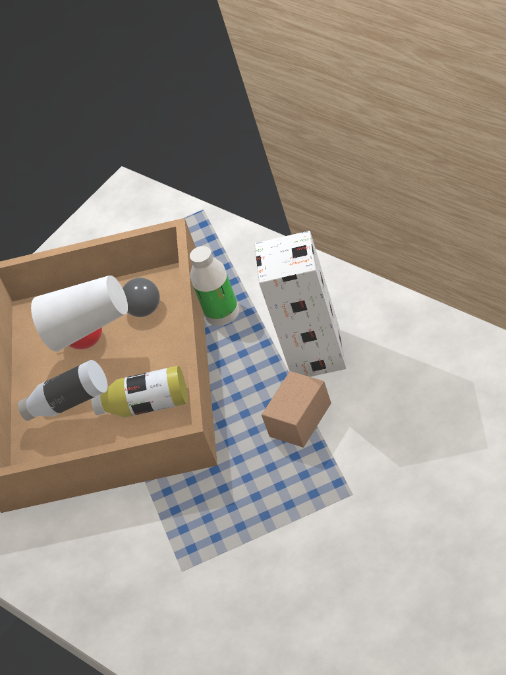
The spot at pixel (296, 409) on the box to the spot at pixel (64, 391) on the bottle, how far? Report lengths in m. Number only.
0.32
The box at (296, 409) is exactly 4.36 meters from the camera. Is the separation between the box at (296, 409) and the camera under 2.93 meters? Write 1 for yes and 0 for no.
0
